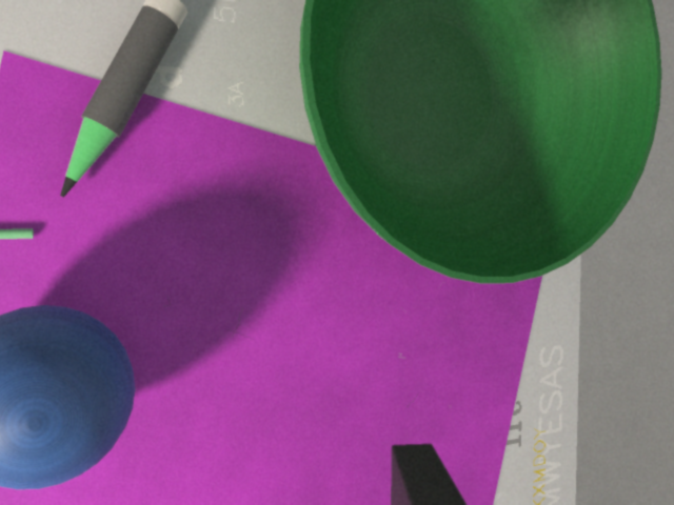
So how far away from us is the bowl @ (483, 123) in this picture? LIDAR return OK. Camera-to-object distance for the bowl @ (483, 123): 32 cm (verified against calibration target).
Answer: 32 cm
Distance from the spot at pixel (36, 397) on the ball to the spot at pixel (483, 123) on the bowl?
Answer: 25.4 cm
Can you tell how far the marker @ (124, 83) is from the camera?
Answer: 23.3 cm
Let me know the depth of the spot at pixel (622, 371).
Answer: 145.6 cm
